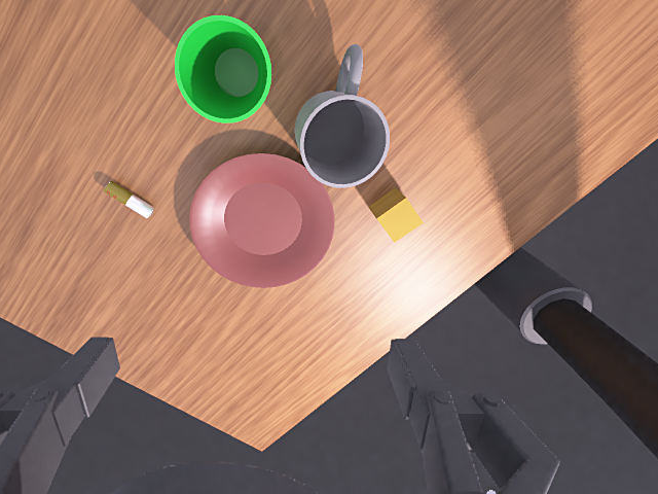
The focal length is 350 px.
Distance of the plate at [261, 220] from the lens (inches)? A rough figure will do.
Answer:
The depth is 15 in.
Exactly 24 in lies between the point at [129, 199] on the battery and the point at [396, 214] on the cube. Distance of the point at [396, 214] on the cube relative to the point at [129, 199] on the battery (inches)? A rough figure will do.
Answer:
Straight line: 24 in.
